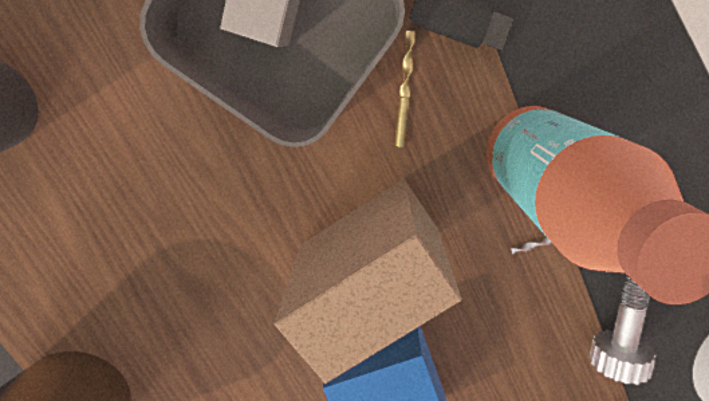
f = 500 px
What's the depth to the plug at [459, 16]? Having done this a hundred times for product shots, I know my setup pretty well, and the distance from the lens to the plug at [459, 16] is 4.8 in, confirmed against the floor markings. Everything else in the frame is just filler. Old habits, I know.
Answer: 4.8 in
